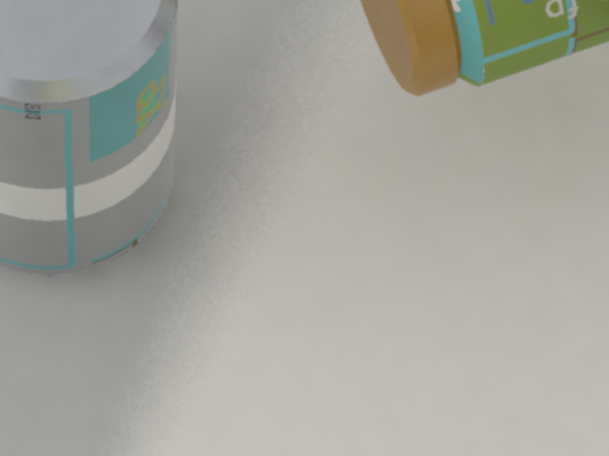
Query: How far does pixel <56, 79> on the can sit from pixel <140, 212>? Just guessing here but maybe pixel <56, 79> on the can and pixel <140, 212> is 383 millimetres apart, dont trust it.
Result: 91 millimetres
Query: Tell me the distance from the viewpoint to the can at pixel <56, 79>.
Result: 962 millimetres
